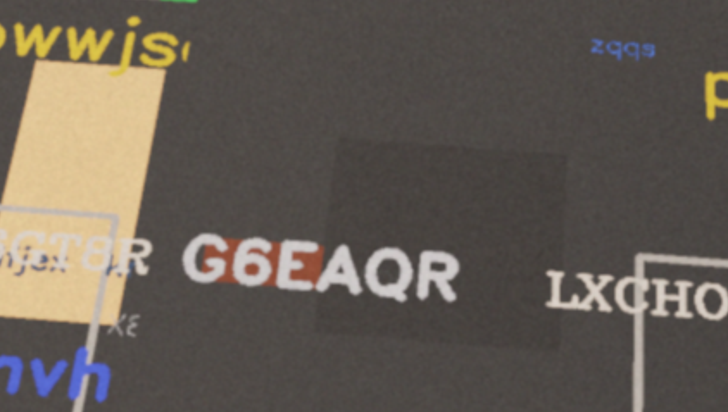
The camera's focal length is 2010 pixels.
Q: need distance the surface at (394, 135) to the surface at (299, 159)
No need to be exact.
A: 1 cm
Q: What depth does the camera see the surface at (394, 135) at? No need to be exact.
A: 21 cm
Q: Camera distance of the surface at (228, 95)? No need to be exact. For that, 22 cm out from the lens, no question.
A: 22 cm
